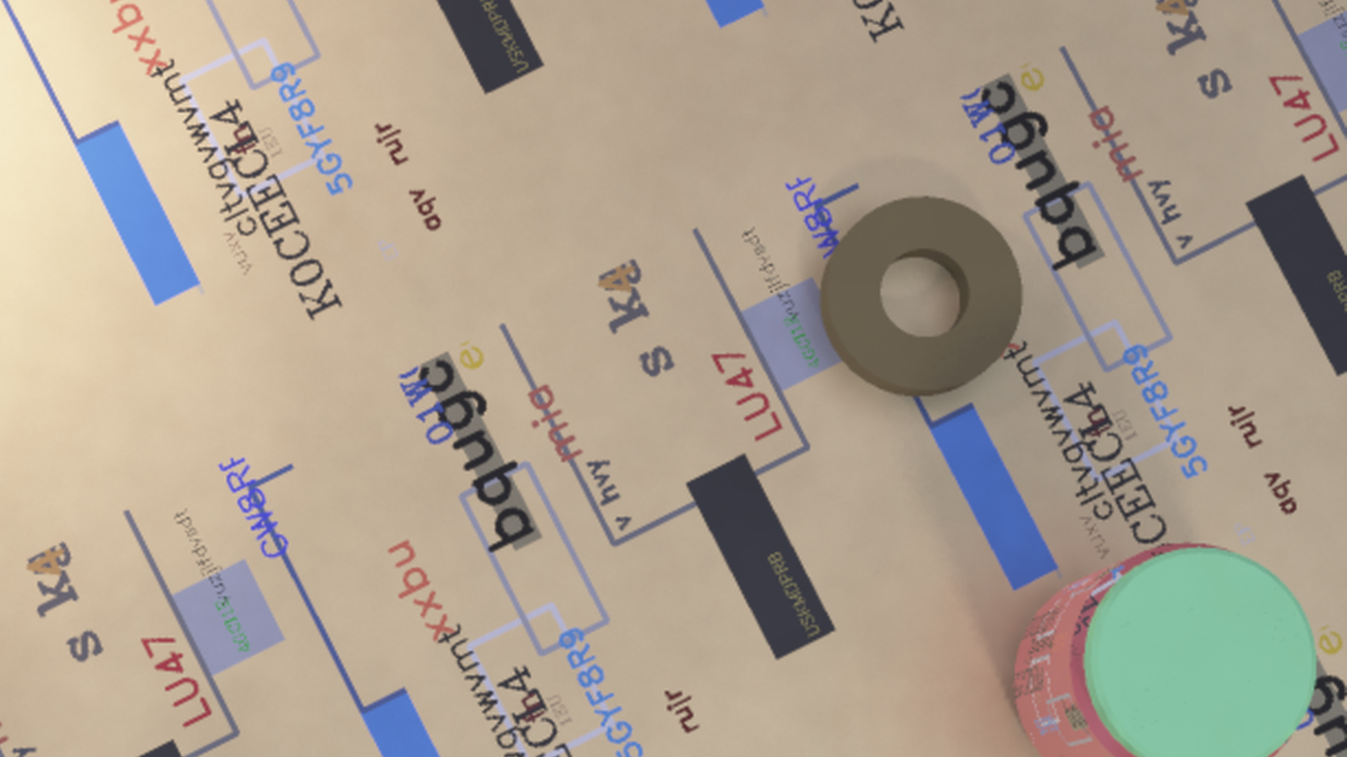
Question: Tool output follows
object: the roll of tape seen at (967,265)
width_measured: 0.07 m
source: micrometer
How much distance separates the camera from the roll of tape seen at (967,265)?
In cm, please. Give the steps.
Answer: True size = 7.0 cm, as given
Edges: (850, 368), (991, 226)
Size in the image = √((991 − 850)² + (368 − 226)²) = 200 px
Focal length ≈ 4470 px
Depth = focal length × true size / size in the image = 4470 × 7.0 / 200 = 156.4 cm
